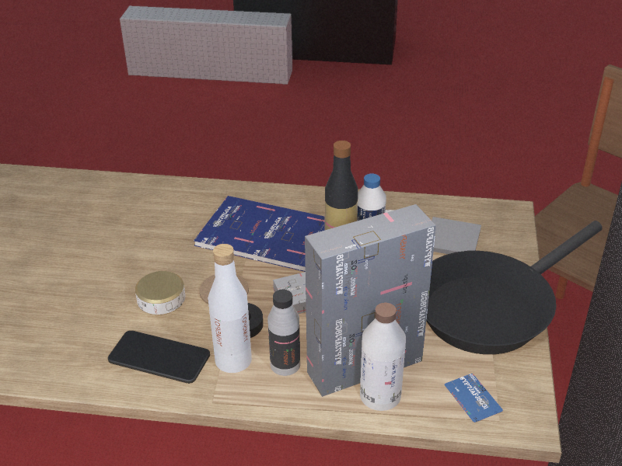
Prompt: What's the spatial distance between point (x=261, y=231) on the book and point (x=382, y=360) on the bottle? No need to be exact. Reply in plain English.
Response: 0.5 m or so.

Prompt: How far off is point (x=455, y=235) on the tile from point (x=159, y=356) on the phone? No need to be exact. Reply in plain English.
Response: Looks like 0.6 m.

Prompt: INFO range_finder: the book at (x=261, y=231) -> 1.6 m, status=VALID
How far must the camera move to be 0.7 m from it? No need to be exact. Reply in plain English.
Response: That comes to 0.9 m.

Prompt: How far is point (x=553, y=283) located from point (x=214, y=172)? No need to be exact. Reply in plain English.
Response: 1.4 m

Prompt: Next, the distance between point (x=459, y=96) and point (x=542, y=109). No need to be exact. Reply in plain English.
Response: It comes to 0.4 m.

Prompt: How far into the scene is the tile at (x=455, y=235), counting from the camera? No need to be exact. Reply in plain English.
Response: 1.6 m.

